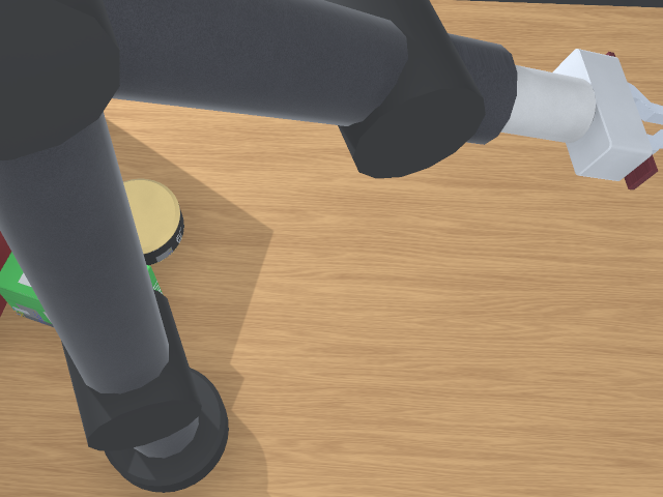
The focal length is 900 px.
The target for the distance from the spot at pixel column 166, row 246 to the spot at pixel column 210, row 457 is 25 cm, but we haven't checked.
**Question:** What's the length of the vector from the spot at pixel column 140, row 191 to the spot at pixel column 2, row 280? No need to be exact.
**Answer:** 16 cm.

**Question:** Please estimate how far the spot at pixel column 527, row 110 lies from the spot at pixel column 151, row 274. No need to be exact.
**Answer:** 40 cm.

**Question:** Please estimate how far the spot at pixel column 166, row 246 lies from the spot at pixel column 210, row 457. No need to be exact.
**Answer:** 21 cm.

